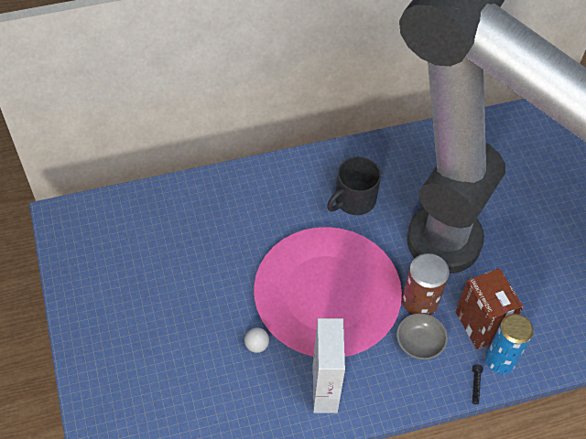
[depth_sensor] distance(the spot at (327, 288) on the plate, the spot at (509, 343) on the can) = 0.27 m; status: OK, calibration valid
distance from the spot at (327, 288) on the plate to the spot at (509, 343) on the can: 0.27 m
